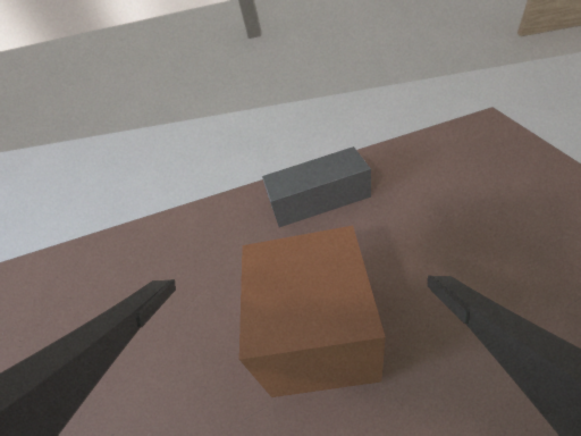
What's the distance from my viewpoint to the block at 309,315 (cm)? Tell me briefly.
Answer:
Somewhere near 12 cm.
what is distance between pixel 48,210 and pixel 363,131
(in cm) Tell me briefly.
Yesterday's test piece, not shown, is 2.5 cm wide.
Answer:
approx 29 cm
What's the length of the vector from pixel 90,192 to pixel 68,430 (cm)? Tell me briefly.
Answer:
Around 20 cm, point to point.
